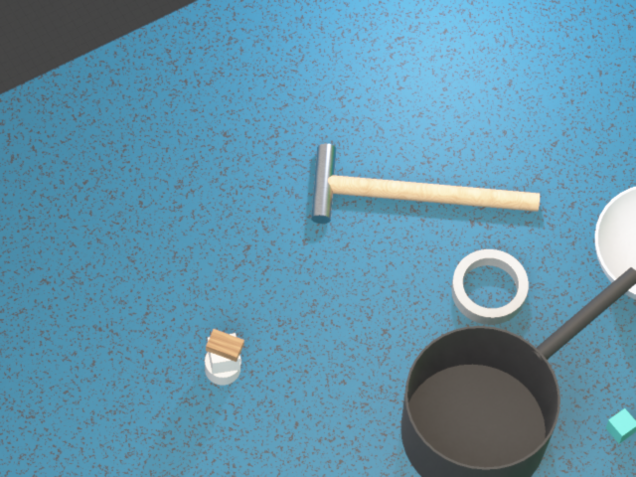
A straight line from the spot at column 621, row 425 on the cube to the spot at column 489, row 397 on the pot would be 0.6 ft long.
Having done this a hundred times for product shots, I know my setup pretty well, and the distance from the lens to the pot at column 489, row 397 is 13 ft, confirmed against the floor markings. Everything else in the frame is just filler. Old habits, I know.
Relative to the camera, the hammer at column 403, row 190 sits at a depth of 13.4 ft.
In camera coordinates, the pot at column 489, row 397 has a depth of 13 ft.
